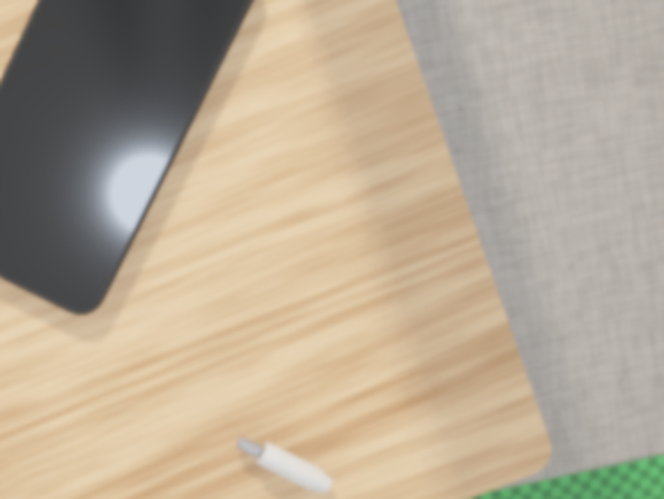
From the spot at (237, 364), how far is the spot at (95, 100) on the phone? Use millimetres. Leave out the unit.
120
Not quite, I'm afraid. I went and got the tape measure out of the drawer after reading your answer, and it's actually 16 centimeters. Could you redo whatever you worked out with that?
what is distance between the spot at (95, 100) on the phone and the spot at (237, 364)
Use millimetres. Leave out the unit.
160
